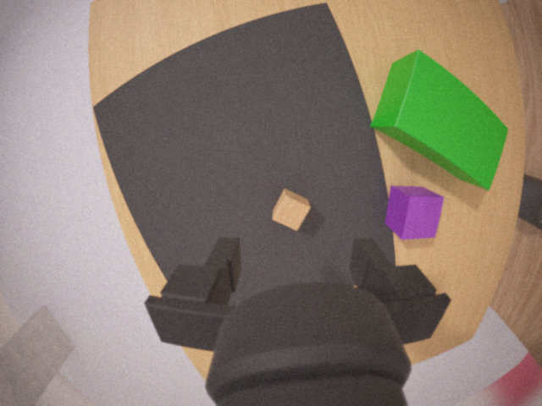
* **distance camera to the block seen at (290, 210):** 0.201 m.
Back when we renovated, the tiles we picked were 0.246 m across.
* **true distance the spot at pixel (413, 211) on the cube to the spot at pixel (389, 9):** 0.213 m.
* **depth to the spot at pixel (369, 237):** 0.234 m.
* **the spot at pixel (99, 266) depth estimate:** 1.065 m.
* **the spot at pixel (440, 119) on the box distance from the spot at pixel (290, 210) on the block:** 0.154 m.
